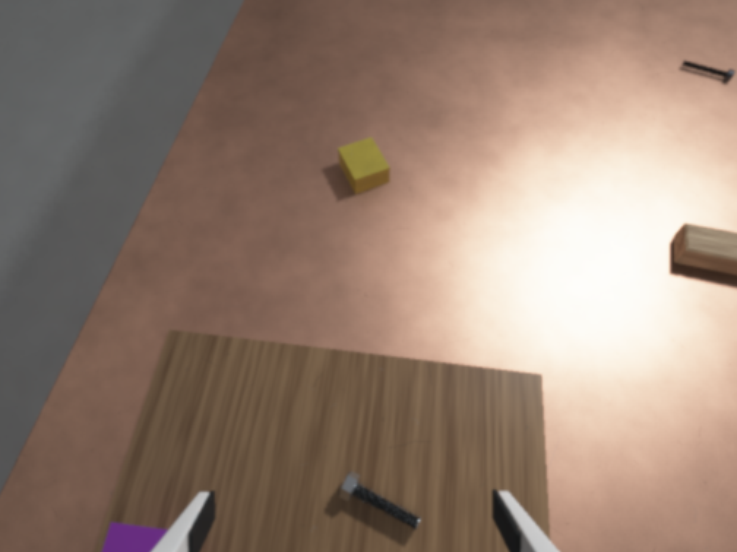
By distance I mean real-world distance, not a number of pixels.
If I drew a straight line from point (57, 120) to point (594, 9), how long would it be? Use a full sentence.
Measured point to point, point (57, 120) and point (594, 9) are 162 cm apart.

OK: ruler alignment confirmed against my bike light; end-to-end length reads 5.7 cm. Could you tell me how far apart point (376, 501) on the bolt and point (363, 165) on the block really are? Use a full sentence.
As the crow flies, point (376, 501) on the bolt to point (363, 165) on the block is 22.3 cm.

